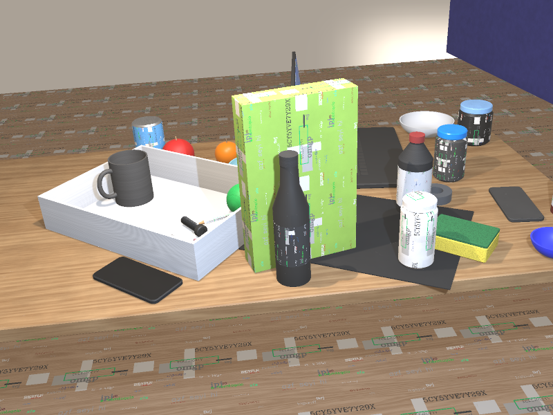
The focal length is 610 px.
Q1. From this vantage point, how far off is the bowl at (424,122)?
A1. around 1.66 m

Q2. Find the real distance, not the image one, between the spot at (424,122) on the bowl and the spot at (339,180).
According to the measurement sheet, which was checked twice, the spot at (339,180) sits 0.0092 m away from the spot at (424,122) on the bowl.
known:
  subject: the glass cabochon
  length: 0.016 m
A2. Roughly 0.707 m. The 0.0092 m figure must have the wrong number or unit.

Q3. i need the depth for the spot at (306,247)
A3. around 1.003 m

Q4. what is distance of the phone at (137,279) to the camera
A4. around 1.054 m

